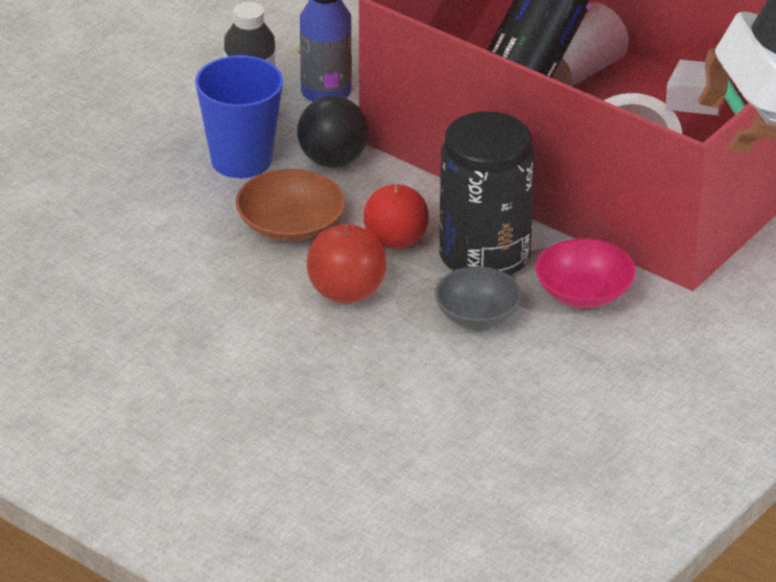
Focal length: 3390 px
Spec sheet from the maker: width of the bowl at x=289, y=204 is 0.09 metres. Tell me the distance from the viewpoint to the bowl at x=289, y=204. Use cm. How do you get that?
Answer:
Real span = 9.0 cm (given)
Endpoints: (236, 204), (344, 204)
Apparent span = 344 − 236 = 108 px
Depth = focal length × real span / apparent span = 3390 × 9.0 / 108 = 282.5 cm
